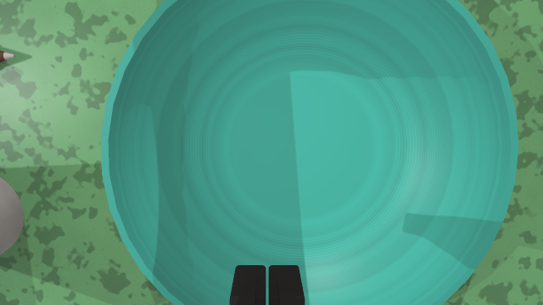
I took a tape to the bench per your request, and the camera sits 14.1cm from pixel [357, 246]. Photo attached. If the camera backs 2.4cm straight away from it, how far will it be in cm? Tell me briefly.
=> Going by the figure you gave, it's 16.5cm.
